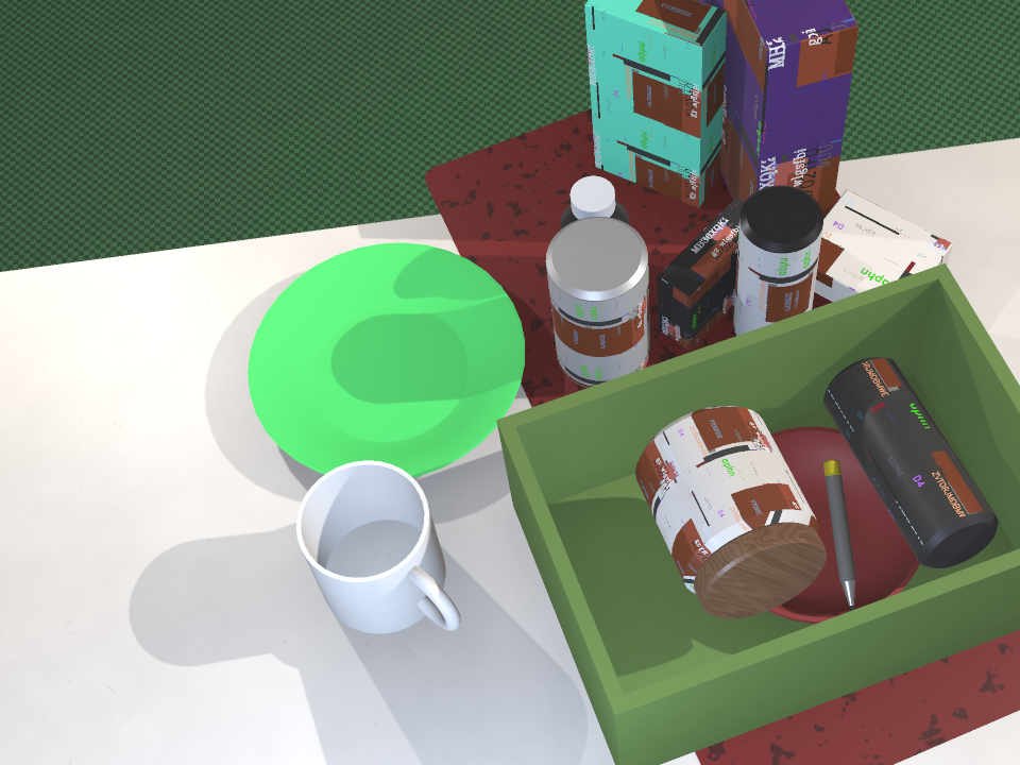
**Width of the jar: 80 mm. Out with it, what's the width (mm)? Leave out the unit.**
80

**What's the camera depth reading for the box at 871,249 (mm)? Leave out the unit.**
1073

